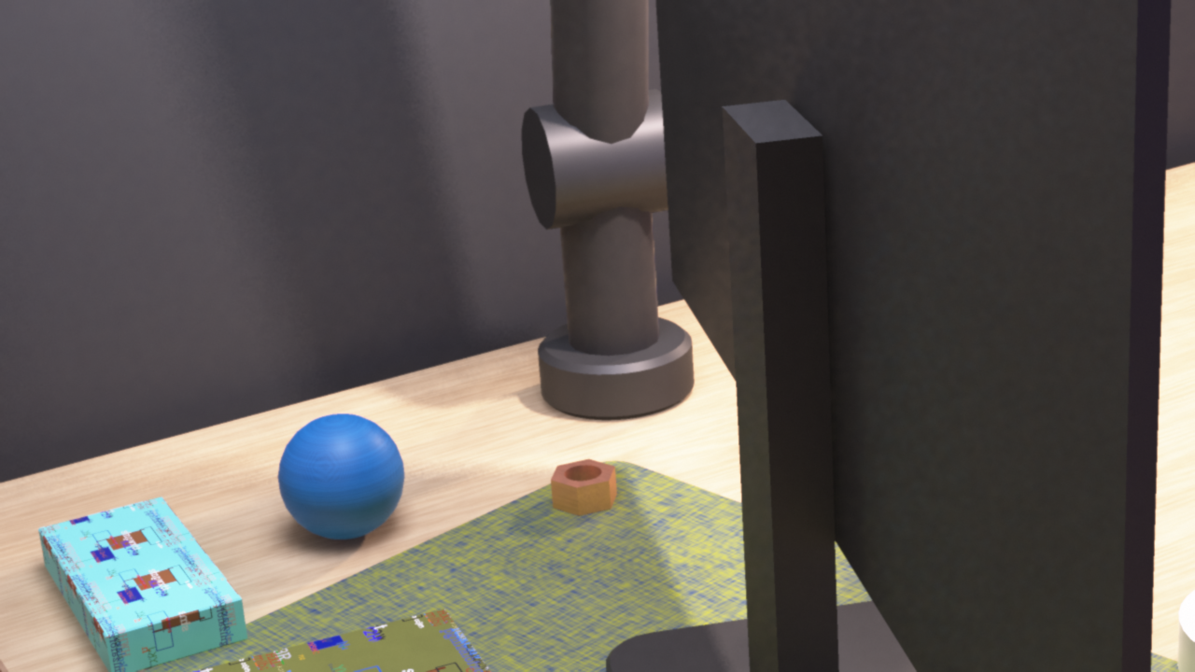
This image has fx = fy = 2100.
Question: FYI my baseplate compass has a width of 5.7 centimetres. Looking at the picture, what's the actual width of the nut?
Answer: Around 3.4 centimetres, I'd say.

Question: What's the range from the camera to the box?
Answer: Close to 103 centimetres.

